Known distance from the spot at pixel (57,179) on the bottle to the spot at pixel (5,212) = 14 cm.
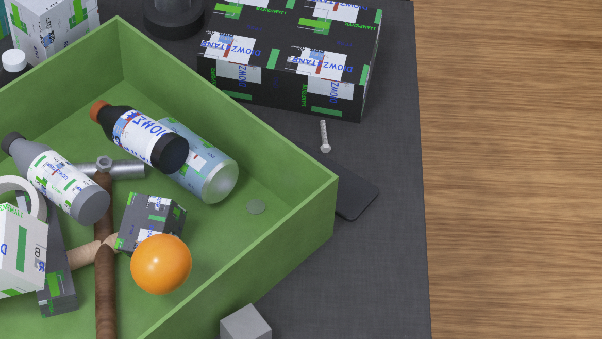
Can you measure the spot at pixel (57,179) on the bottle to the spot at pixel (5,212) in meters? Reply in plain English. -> I get 0.14 m.
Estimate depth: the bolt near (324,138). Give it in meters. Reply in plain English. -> Depth: 1.58 m.
